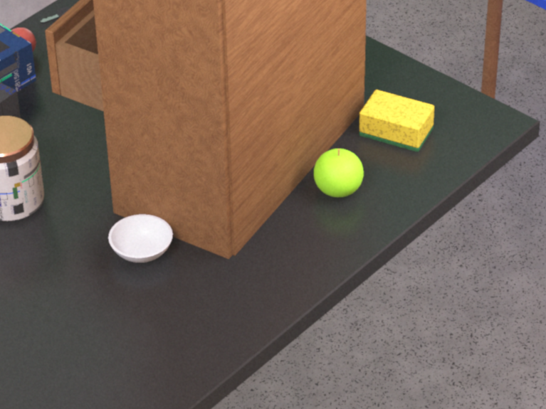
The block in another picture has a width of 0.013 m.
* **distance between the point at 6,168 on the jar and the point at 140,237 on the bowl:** 0.19 m
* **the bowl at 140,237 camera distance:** 2.33 m
